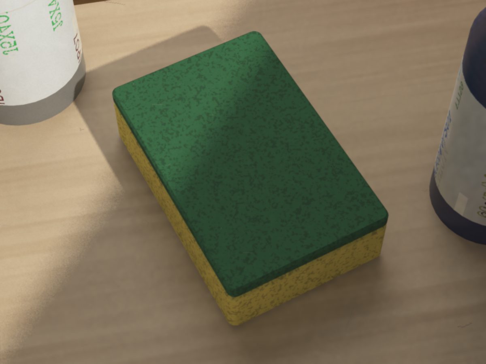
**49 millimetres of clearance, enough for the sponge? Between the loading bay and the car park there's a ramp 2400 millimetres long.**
no

